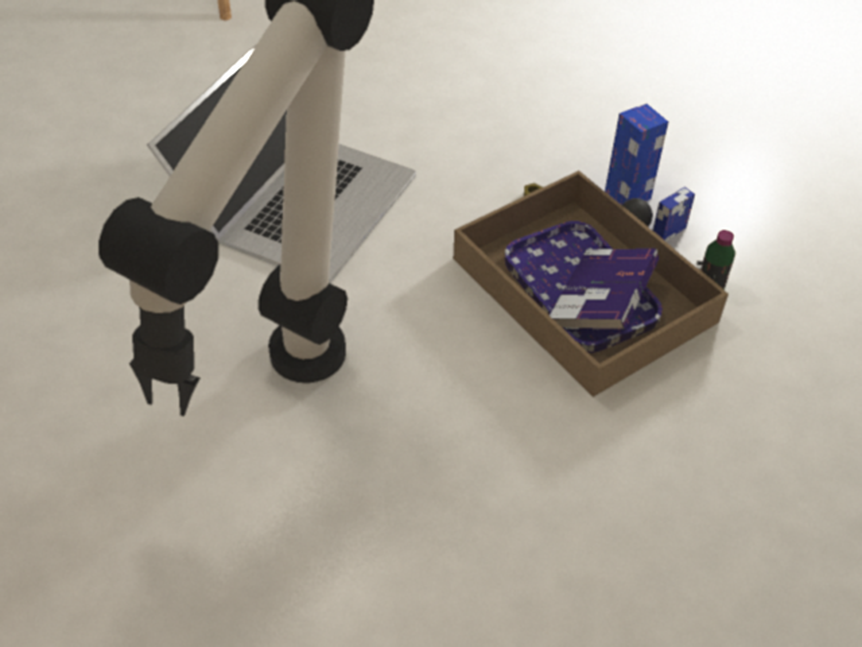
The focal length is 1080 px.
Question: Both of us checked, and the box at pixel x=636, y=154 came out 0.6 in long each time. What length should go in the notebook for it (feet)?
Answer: 0.6 in can't be right. It looks like about 0.6 feet.

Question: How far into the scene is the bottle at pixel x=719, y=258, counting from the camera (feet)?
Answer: 6.3 feet

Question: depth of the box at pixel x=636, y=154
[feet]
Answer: 6.6 feet

